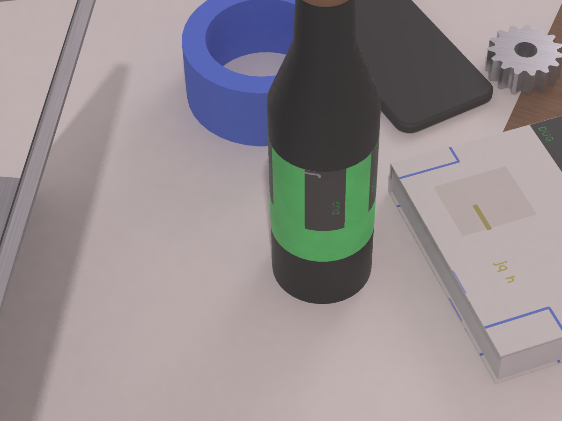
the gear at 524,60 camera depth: 0.883 m
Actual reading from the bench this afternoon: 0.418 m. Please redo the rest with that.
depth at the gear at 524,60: 0.418 m
